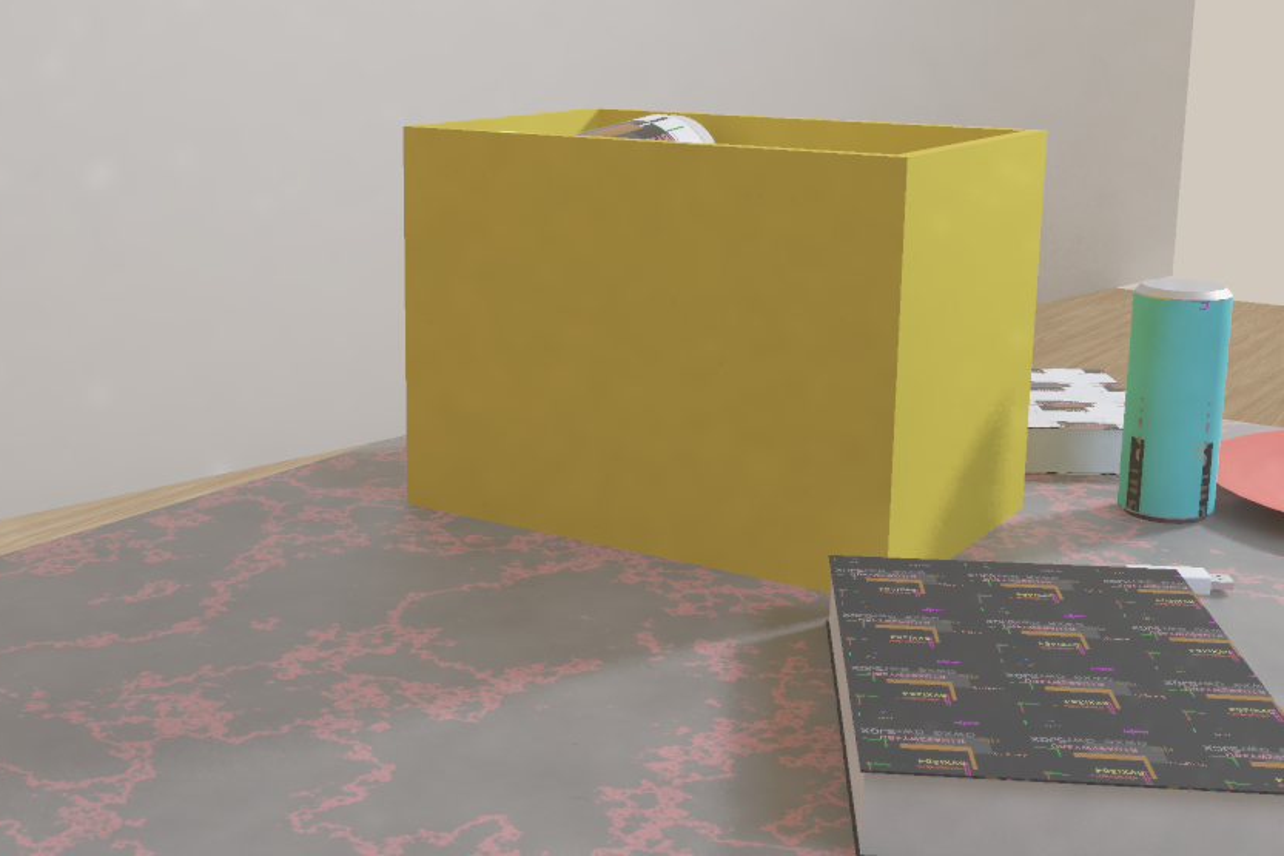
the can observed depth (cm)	97.9
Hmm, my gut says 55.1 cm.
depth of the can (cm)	97.9
